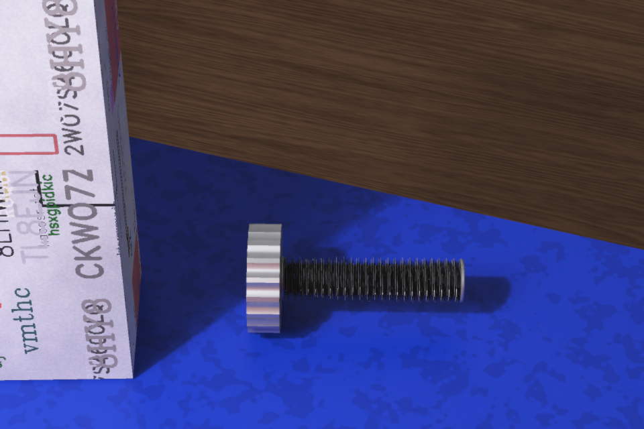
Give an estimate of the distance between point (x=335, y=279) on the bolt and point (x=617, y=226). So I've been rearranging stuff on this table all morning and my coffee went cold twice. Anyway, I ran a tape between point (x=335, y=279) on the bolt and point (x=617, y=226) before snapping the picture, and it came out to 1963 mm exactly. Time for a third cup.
1963 mm

